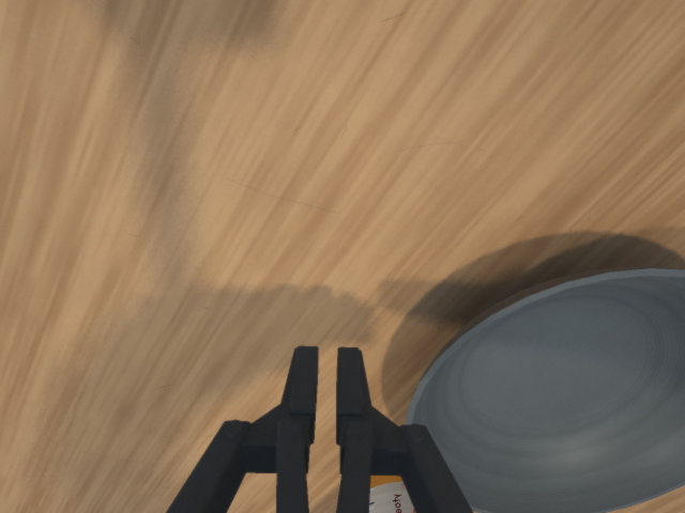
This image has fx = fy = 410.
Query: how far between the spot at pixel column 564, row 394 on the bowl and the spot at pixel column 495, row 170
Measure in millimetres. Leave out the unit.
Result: 133
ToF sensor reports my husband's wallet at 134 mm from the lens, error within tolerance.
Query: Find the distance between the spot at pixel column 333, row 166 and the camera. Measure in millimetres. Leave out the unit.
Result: 153
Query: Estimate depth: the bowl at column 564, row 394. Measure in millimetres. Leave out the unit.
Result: 211
